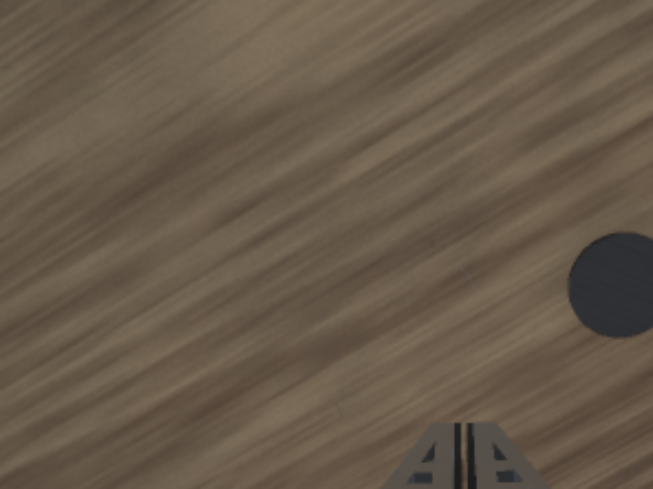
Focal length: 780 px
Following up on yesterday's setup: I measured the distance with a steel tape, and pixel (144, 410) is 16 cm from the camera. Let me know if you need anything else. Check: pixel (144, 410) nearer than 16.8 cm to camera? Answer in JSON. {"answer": true}
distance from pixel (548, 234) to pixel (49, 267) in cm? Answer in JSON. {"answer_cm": 9.3}
